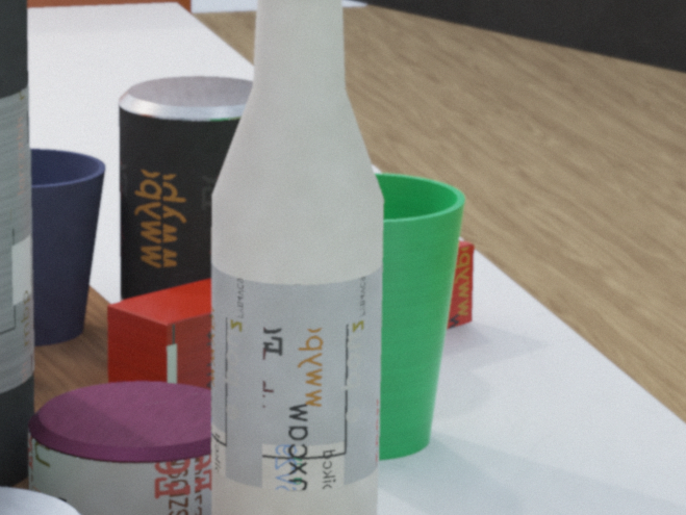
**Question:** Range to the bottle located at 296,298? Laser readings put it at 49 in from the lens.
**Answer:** 49 in

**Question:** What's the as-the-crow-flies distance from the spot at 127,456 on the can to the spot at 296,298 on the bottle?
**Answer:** 5.7 in

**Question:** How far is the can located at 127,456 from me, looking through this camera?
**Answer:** 52.7 in

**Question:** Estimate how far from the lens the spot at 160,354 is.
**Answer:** 60 in

